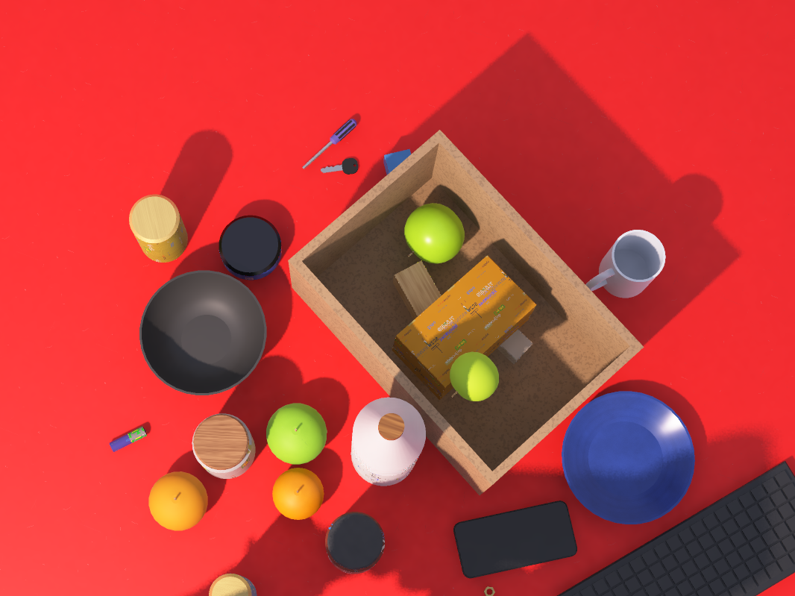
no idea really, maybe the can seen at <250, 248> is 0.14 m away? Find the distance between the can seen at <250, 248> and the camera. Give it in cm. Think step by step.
True span ≈ 8.4 cm
Edge pixels: (221, 257), (279, 237)
Apparent span = sqrt((279 - 221)^2 + (257 - 237)^2) = 61 px
Focal length ≈ 1550 px
Depth = focal length * true span / apparent span = 1550 * 8.4 / 61 = 213.4 cm
